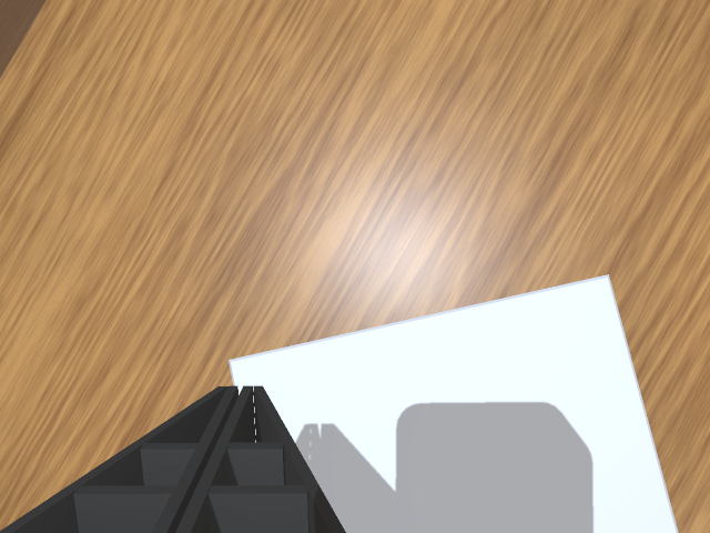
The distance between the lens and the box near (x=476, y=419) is 18.8 cm.
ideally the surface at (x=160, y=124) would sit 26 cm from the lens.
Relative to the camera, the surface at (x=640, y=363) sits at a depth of 24 cm.
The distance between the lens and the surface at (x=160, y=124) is 26.8 cm.
